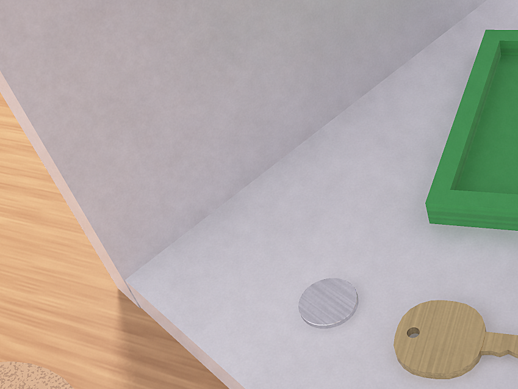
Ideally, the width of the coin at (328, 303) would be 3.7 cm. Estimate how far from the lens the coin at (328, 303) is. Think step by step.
Real size ≈ 1.9 cm
Opposite edges: (301, 314), (356, 292)
Apparent size = √((356 - 301)² + (314 - 292)²) = 59 px
Focal length ≈ 950 px
Depth = focal length × real size / apparent size = 950 × 1.9 / 59 = 30.6 cm
